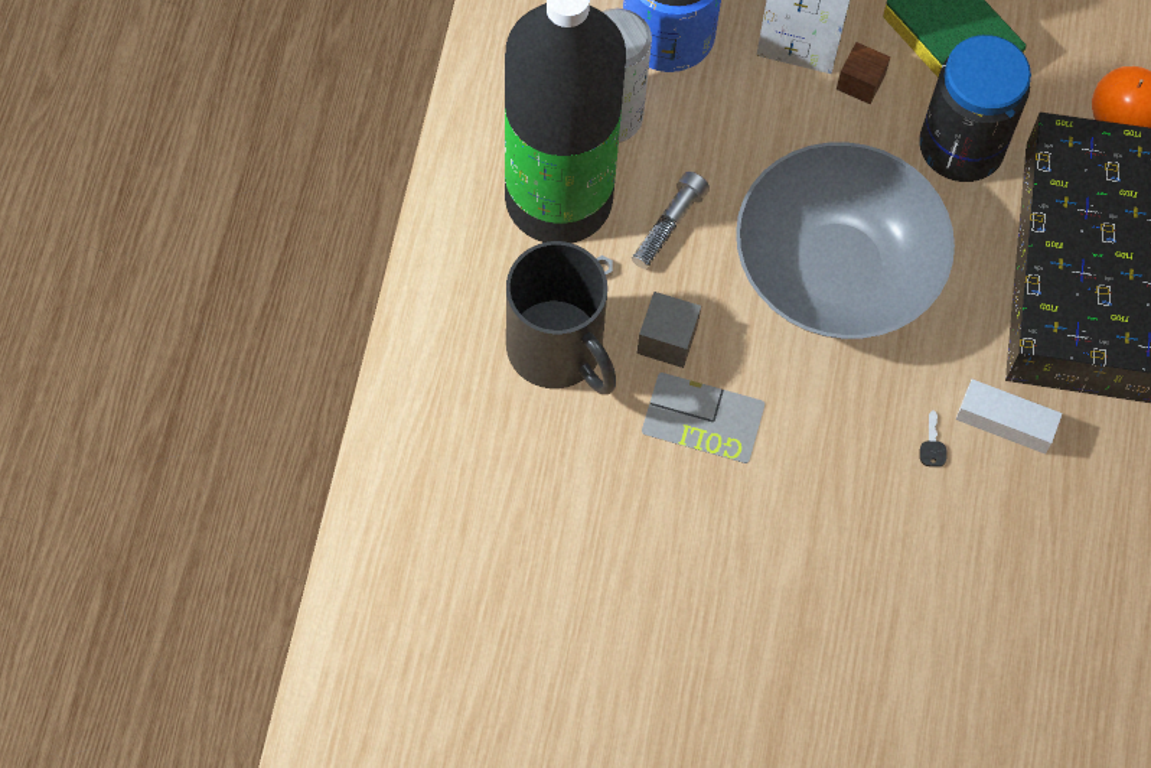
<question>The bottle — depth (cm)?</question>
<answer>179</answer>
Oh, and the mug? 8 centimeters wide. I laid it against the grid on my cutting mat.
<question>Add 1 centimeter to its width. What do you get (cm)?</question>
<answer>9</answer>
